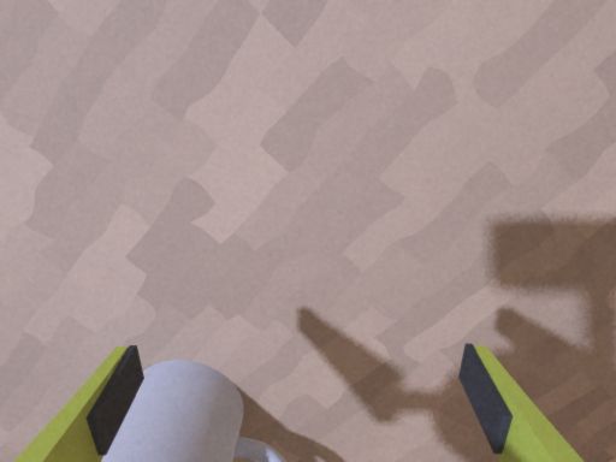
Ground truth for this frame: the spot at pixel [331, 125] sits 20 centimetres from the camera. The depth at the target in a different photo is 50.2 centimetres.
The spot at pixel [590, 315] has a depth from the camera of 23.5 centimetres.
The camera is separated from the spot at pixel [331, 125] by 20 centimetres.
